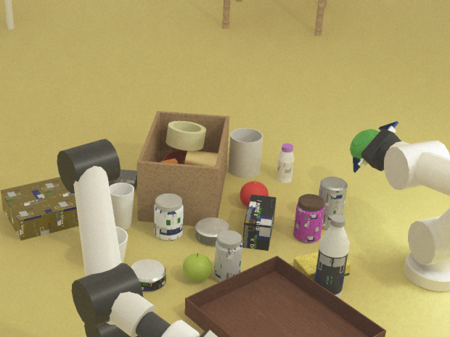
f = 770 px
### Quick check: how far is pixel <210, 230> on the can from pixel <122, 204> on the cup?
0.22 m

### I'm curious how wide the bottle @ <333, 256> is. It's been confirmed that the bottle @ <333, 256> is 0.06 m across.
0.06 m

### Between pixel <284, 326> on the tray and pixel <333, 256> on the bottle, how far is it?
0.18 m

